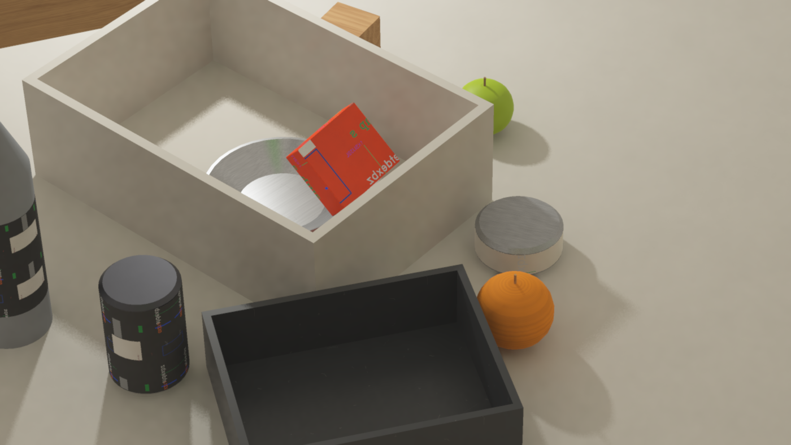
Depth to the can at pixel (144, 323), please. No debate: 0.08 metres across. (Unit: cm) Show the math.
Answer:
True size = 8.0 cm (your figure)
Endpoints: (103, 329), (185, 319)
Apparent size = √((185 − 103)² + (329 − 319)²) = 83 px
Focal length ≈ 2380 px
Distance from the camera = focal length × true size / apparent size = 2380 × 8.0 / 83 = 229.4 cm
